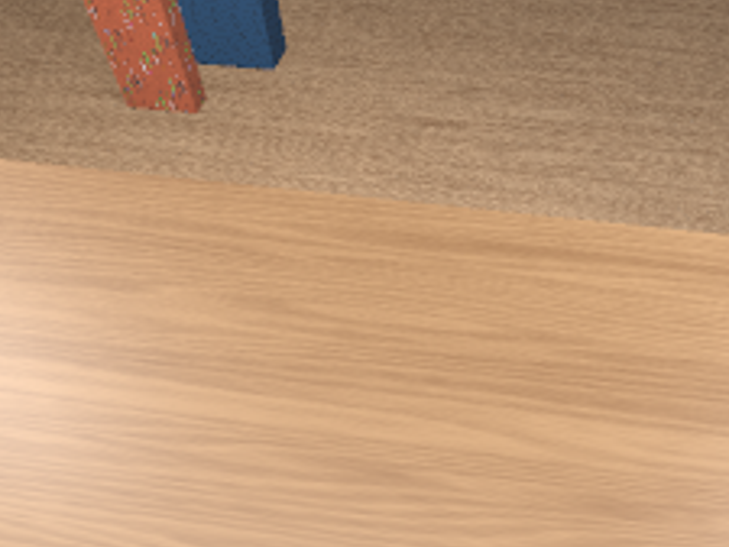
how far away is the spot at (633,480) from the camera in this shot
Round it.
approx. 16 cm
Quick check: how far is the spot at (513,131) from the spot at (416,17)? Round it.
approx. 53 cm
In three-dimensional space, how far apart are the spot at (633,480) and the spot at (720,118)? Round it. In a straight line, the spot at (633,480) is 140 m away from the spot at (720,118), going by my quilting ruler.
About 143 cm, going by the photo. Is 140 m a typo?
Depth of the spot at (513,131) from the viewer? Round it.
approx. 135 cm
